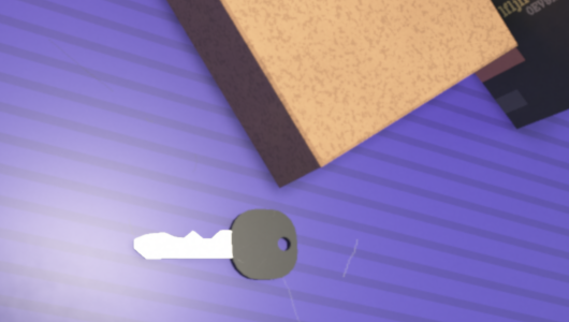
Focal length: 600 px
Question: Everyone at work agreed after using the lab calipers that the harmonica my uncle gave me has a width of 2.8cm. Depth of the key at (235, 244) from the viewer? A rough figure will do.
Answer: ~17cm.

